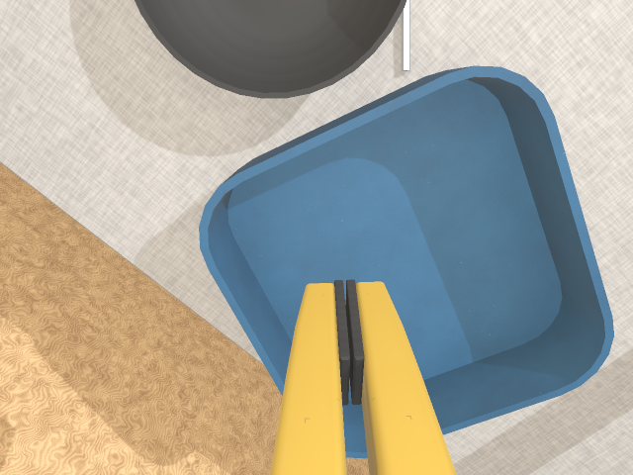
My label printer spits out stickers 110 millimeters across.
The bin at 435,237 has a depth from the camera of 298 millimeters.
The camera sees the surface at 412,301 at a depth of 314 millimeters.
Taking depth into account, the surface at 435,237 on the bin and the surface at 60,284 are 566 millimeters apart.
